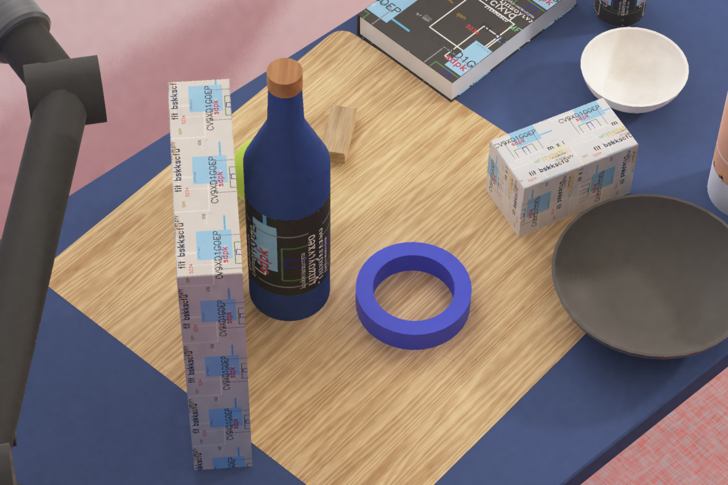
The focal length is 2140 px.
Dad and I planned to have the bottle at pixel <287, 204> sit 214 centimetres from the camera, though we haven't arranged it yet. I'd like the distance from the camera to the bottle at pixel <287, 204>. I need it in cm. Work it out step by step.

Actual size ≈ 7.4 cm
Opposite edges: (244, 189), (330, 189)
Size in the image = 330 − 244 = 86 px
Distance from the camera = focal length × actual size / size in the image = 2140 × 7.4 / 86 = 184.1 cm
